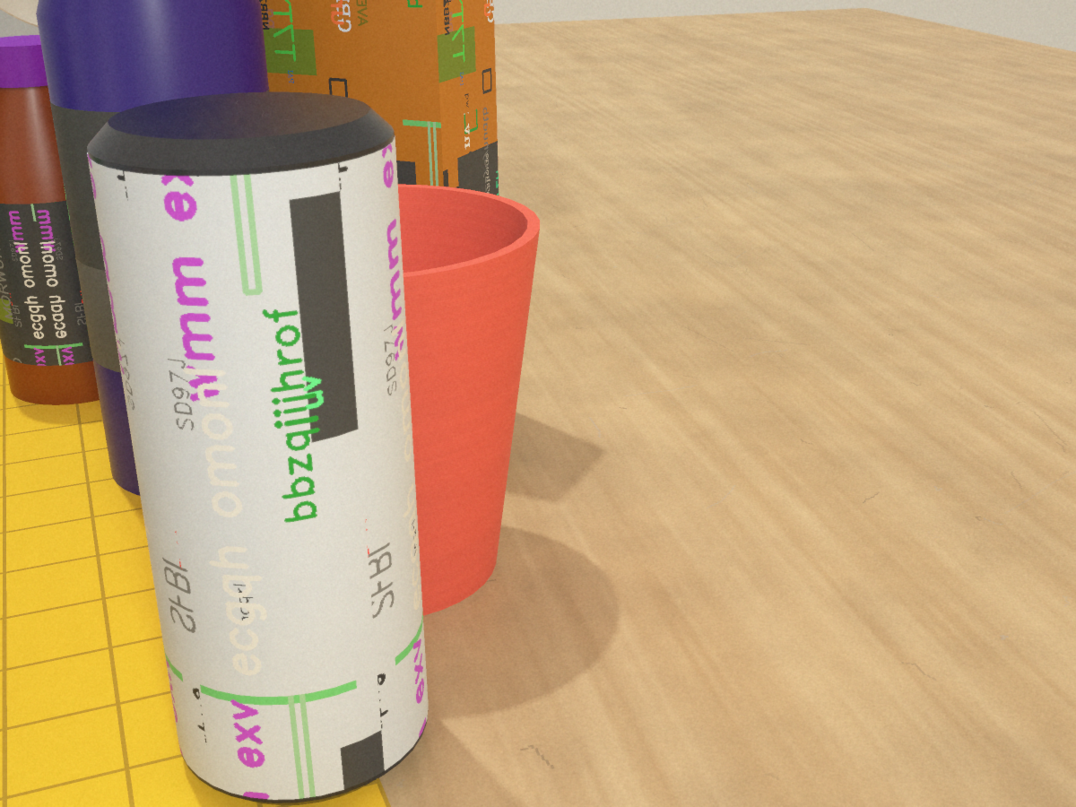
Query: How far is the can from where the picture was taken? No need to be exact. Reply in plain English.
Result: The can is at a depth of 22 cm.
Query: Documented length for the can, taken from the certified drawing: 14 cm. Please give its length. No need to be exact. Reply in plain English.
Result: Along its longest axis, the can measures 14 cm.
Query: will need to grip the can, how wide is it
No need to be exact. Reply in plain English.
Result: In reality, the can is 5 cm wide.
